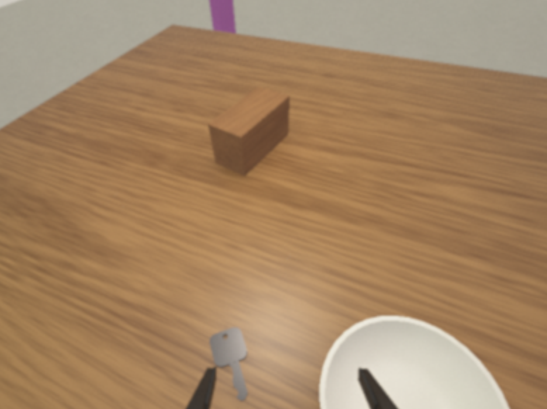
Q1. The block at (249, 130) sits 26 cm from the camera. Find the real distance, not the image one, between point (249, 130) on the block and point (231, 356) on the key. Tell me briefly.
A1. I get 17.2 cm.

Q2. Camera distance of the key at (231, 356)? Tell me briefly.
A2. The camera is 17.5 cm from the key at (231, 356).

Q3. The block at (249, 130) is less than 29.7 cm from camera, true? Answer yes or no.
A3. yes

